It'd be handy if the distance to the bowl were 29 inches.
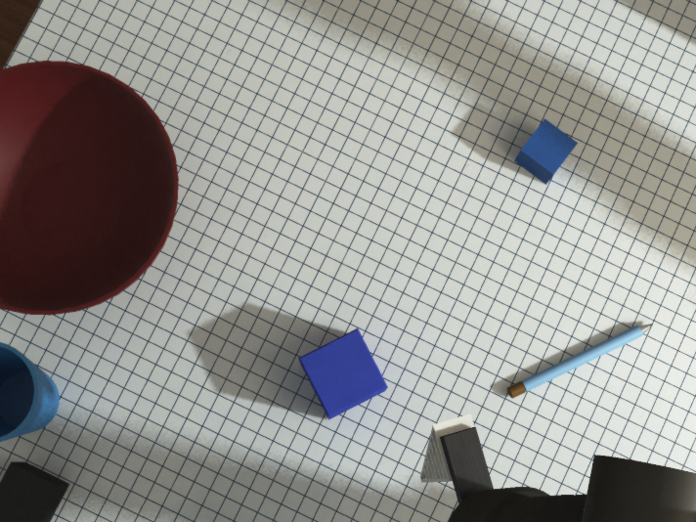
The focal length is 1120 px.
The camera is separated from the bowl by 35.8 inches.
